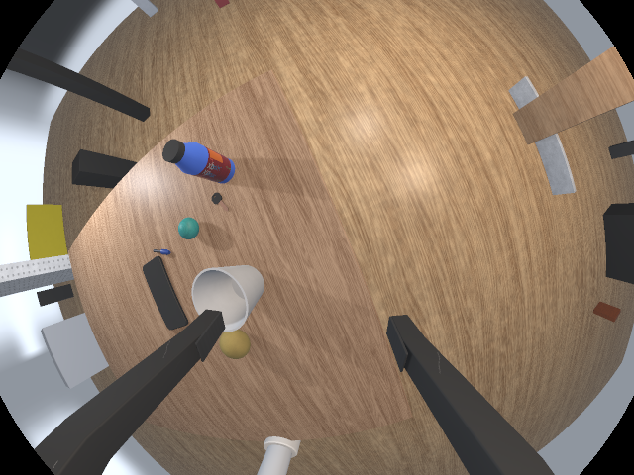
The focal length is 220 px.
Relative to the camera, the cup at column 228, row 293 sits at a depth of 34.3 centimeters.
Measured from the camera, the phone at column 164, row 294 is 38 centimeters away.
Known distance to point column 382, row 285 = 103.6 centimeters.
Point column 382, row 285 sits 103.6 centimeters from the camera.
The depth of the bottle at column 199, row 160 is 25.2 centimeters.
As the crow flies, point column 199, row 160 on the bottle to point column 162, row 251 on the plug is 23.4 centimeters.
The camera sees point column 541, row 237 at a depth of 87.8 centimeters.
